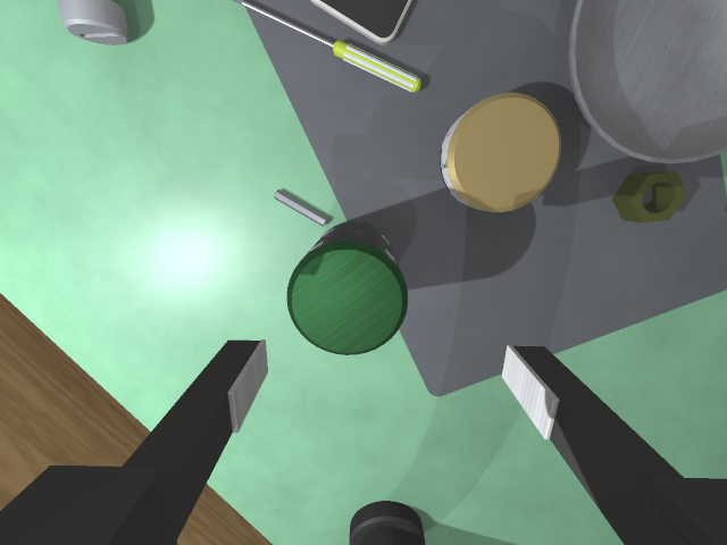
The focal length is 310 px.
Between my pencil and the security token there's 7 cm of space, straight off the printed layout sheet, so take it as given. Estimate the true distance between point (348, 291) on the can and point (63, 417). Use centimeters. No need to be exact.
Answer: 35 cm
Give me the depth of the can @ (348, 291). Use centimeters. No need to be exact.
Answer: 18 cm
